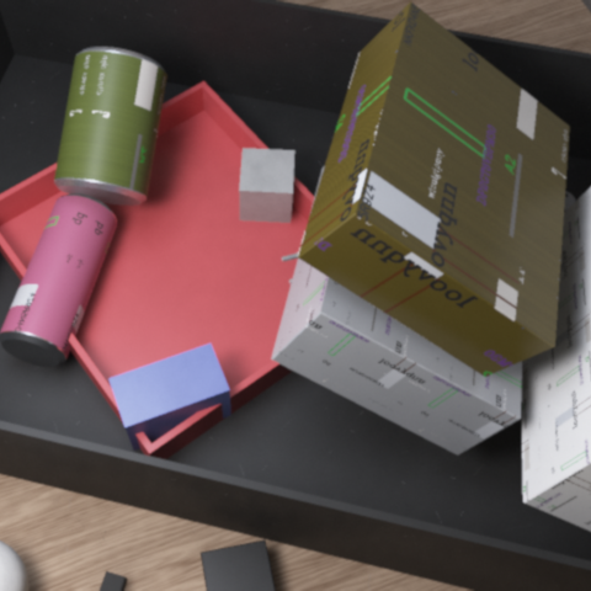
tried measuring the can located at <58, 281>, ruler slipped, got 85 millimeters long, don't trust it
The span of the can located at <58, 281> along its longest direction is 139 millimeters.
